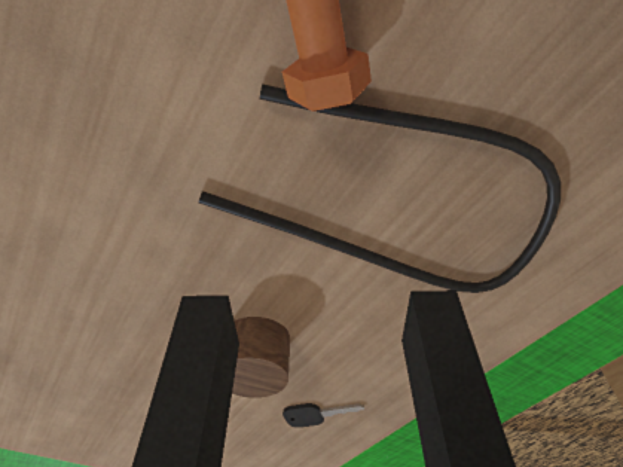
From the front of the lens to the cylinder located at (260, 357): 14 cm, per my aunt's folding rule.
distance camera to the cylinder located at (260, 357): 14 cm
